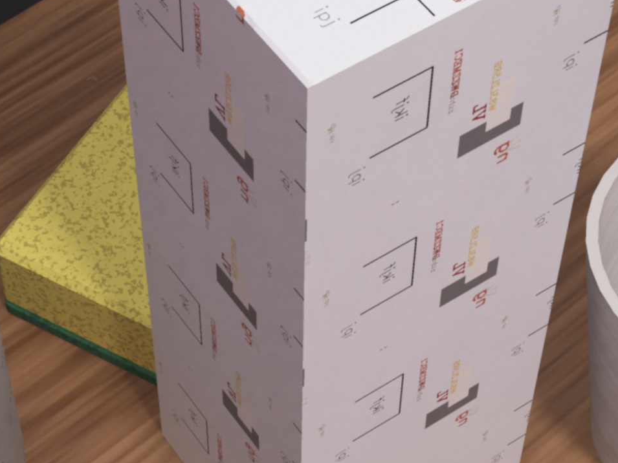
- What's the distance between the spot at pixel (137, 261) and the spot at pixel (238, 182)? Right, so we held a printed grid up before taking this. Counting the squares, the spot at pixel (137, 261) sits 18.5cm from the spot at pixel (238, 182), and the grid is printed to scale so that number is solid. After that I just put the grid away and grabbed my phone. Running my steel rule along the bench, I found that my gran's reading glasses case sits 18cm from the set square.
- 18.5cm.
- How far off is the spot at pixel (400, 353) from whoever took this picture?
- Roughly 50.8cm.
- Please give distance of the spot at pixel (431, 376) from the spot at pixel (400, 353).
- Roughly 2.6cm.
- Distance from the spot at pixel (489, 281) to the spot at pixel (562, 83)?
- Roughly 7.4cm.
